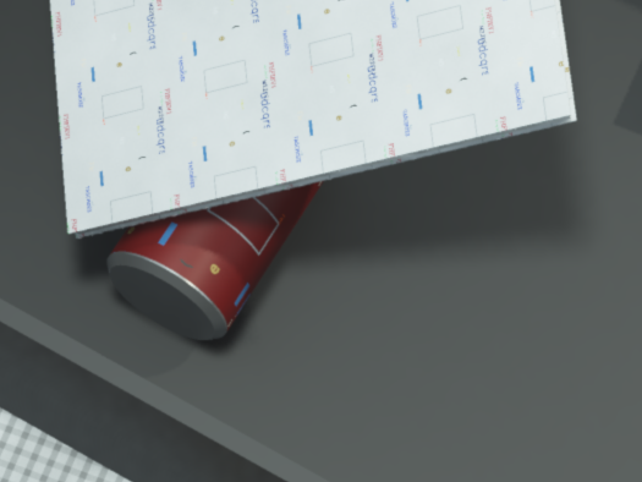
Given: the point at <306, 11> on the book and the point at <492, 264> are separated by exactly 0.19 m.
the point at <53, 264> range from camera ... 1.6 m
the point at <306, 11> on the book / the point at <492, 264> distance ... 0.19 m
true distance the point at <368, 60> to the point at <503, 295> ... 0.18 m
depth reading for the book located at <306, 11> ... 1.51 m
